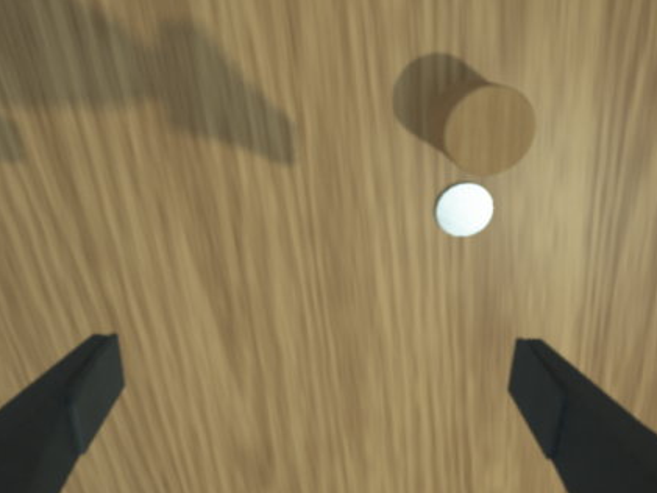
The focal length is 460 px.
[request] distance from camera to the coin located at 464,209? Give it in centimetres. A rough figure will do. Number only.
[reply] 21
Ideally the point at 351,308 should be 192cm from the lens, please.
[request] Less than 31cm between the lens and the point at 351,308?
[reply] yes
